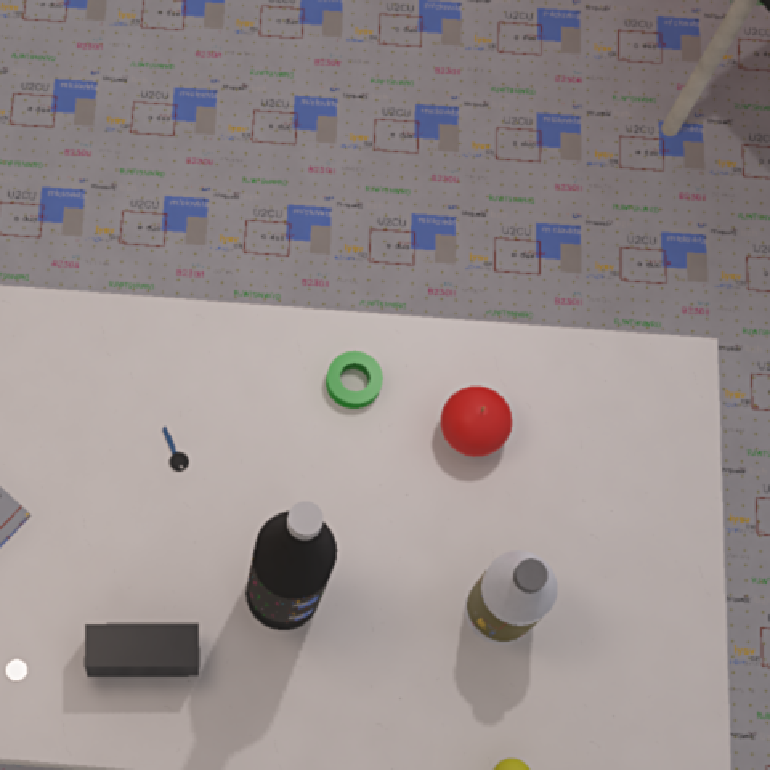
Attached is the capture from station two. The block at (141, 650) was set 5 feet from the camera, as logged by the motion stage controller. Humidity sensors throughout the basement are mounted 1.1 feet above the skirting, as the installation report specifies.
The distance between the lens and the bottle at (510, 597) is 5 feet.
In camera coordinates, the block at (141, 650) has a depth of 5 feet.
